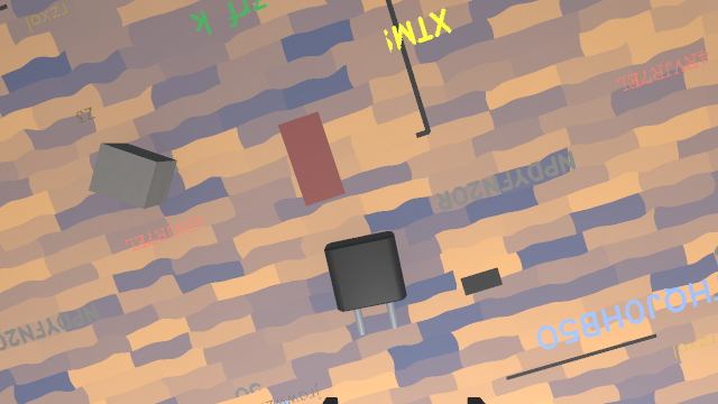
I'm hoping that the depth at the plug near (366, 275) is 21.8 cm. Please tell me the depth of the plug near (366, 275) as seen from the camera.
Roughly 23.9 cm.
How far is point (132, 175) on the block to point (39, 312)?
Roughly 11.6 cm.
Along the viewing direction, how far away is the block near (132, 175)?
Roughly 22.8 cm.
